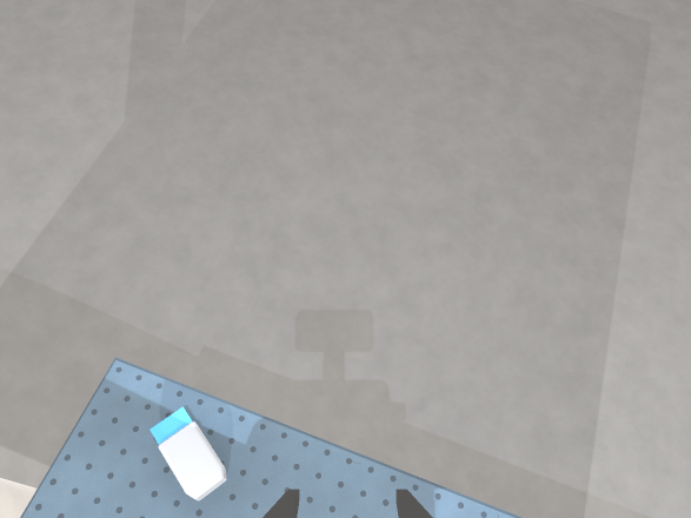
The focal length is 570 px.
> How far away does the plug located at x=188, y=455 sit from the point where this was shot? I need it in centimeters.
I'd say 33.7 cm.
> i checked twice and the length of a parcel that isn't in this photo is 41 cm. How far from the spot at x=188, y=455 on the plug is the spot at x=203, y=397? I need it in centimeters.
That's roughly 4.1 cm.
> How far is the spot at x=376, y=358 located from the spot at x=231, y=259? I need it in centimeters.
39.1 cm or so.
